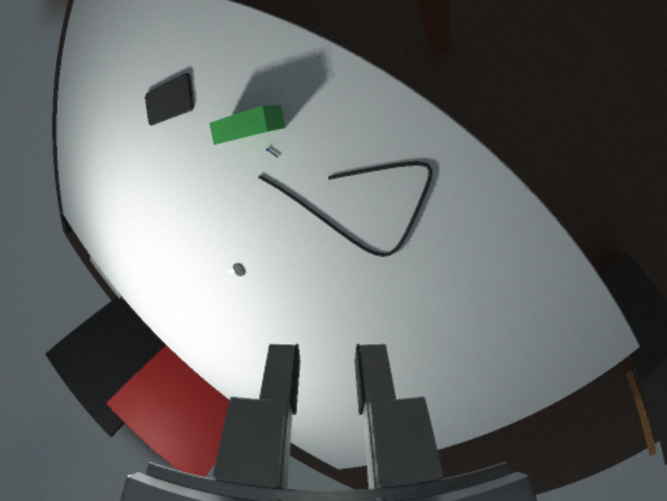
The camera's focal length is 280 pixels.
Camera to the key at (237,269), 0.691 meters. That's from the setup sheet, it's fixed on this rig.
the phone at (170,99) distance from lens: 0.525 meters.
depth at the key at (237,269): 0.691 meters.
